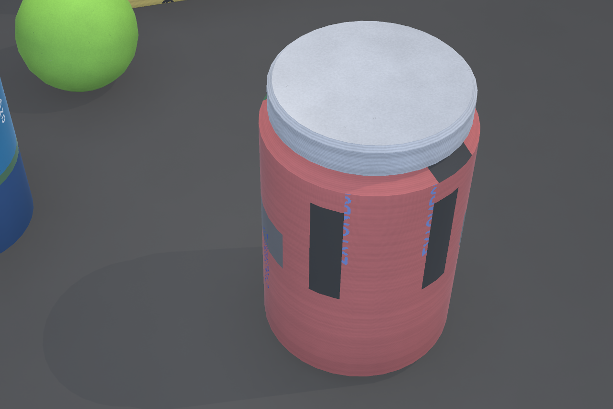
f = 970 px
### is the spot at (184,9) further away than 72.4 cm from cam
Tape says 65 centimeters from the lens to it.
nope

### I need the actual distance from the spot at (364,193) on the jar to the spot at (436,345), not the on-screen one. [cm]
12.9

